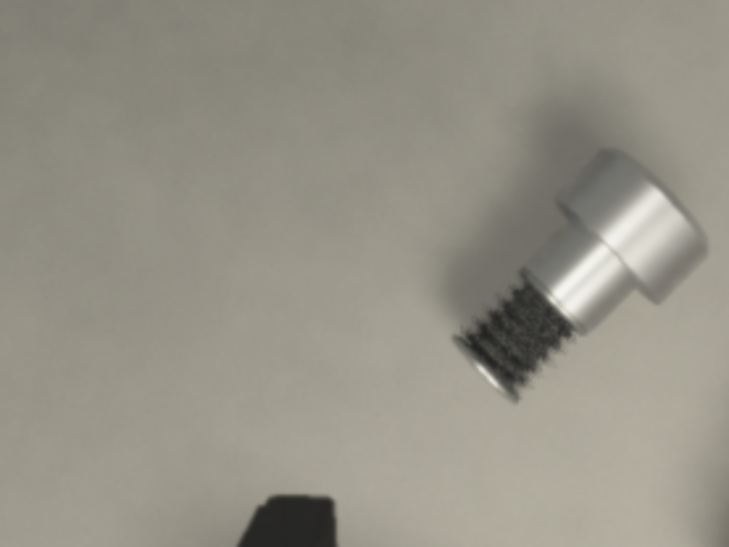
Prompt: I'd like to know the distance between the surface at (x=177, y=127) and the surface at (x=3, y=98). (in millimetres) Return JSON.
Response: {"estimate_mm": 42}

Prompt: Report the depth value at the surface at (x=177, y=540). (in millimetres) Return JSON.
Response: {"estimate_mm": 256}

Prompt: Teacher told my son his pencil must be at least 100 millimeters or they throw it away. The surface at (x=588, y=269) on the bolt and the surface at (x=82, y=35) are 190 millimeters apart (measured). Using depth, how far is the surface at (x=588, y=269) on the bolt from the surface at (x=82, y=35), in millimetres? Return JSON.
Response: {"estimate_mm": 190}

